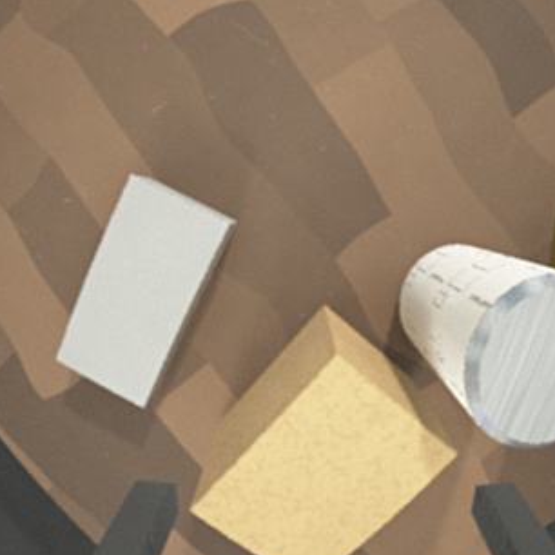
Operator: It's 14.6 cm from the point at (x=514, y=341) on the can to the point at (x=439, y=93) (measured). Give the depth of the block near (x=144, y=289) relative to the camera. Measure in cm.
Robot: 22.1
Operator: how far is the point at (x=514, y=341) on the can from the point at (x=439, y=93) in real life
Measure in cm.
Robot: 14.6
